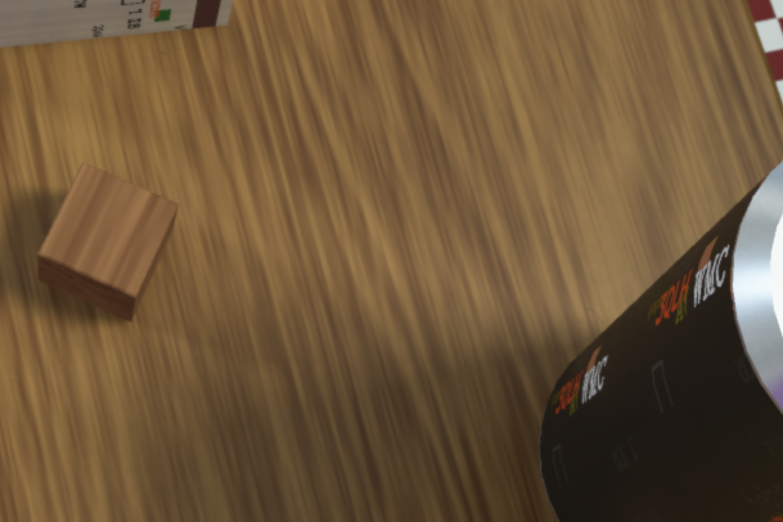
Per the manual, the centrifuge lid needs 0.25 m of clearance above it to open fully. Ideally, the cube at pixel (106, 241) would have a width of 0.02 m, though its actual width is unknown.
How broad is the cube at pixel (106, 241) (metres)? 0.021
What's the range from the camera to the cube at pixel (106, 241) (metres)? 0.411
